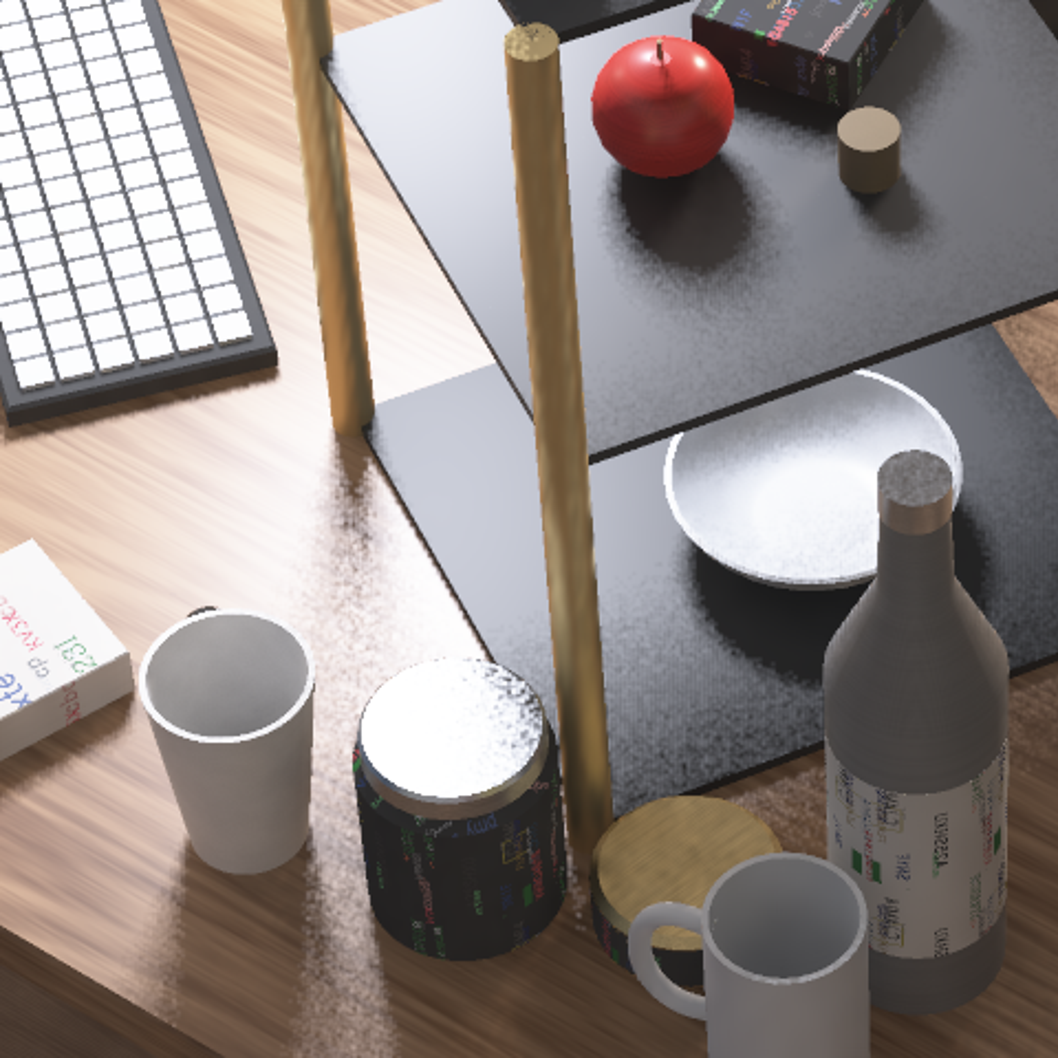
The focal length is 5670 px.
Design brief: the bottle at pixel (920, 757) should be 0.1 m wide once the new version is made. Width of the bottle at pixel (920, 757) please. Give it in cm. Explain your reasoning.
Depth ≈ 232.1 cm
Endpoints: (825, 732), (1008, 732)
Size in the image = 1008 − 825 = 183 px
Actual size = depth × size in the image ÷ focal length = 232.1 × 183 ÷ 5670 = 7.5 cm
